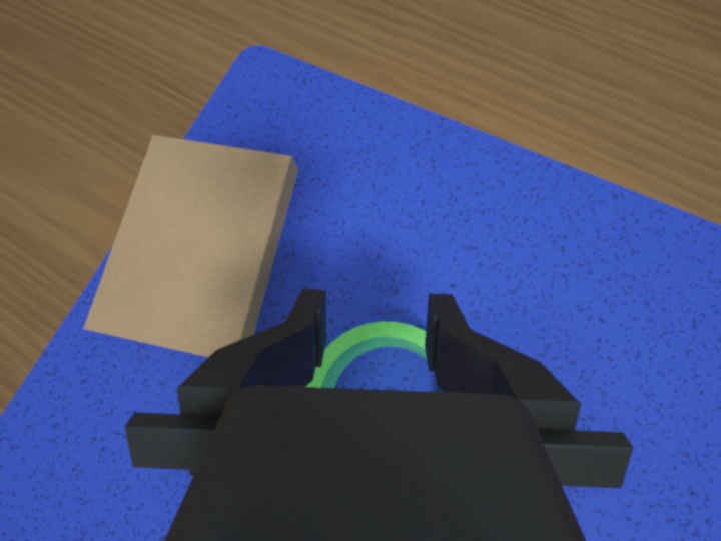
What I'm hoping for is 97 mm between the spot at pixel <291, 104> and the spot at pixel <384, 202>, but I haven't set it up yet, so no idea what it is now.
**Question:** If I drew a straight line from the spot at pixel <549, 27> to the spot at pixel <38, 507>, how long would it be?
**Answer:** 503 mm.

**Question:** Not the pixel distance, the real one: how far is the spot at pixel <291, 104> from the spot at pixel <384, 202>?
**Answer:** 113 mm.

